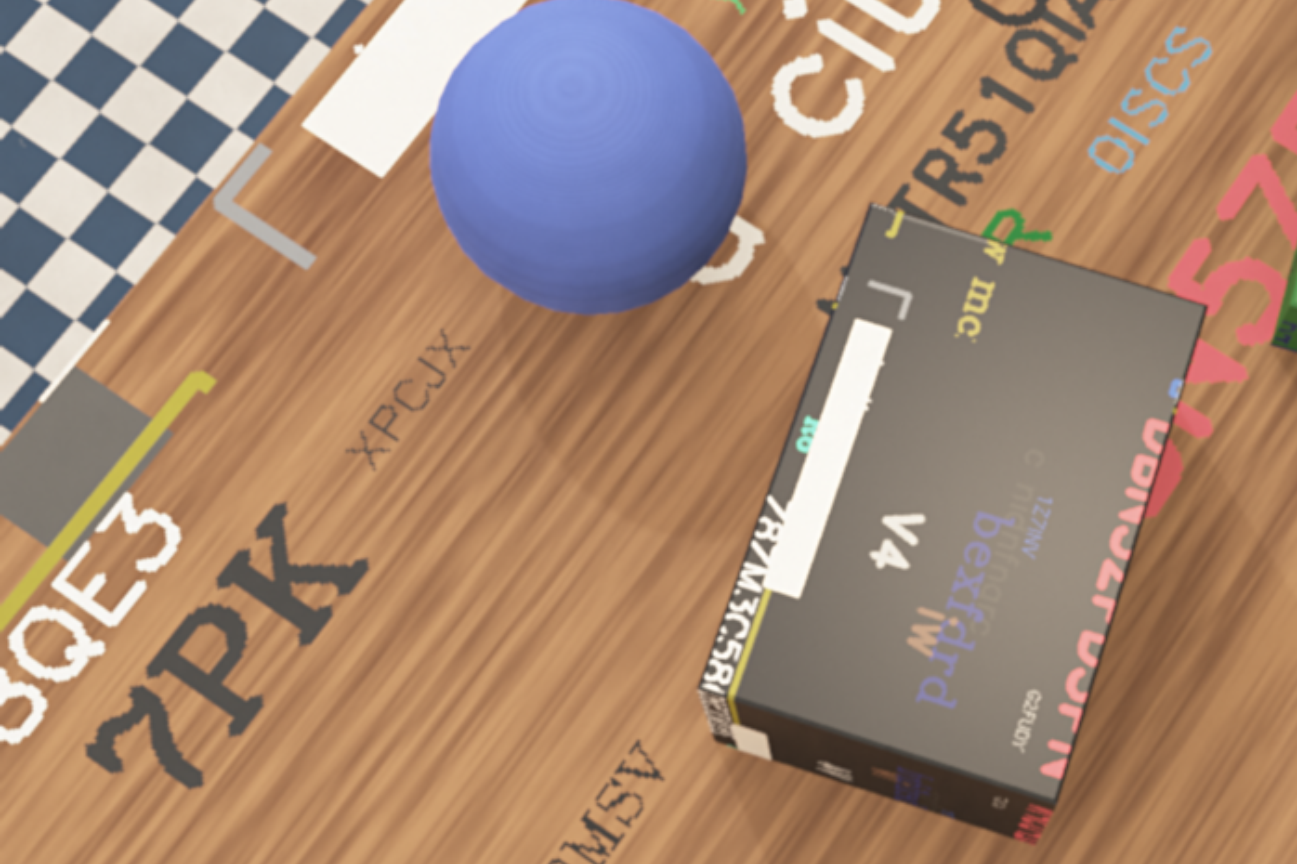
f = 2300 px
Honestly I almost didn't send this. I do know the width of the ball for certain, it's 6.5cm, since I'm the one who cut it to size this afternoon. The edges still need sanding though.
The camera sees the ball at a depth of 45.7cm.
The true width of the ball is 6.5cm.
